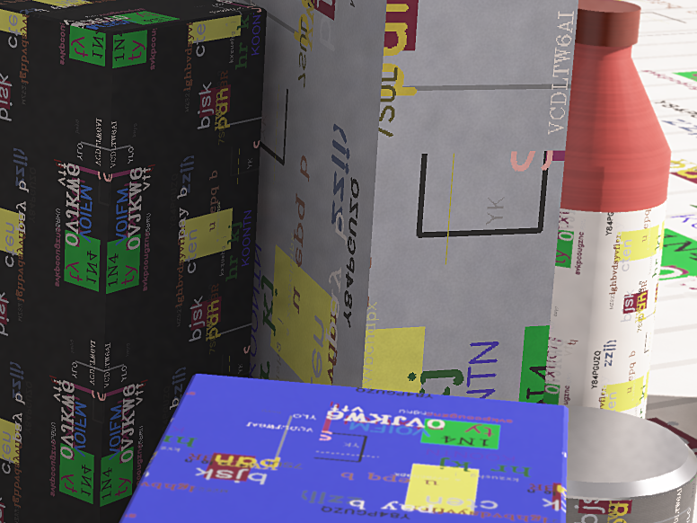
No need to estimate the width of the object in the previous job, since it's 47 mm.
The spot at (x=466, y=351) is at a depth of 633 mm.
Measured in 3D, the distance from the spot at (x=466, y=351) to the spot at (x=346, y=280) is 39 mm.
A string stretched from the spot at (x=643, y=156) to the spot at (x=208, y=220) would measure 239 mm.
